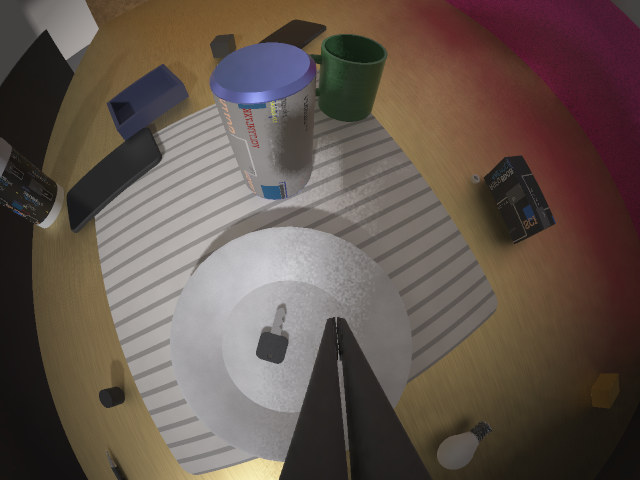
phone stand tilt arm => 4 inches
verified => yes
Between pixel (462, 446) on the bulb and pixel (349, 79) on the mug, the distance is 13 inches.
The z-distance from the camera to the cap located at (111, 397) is 6 inches.
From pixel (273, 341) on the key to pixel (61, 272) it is 11 inches.
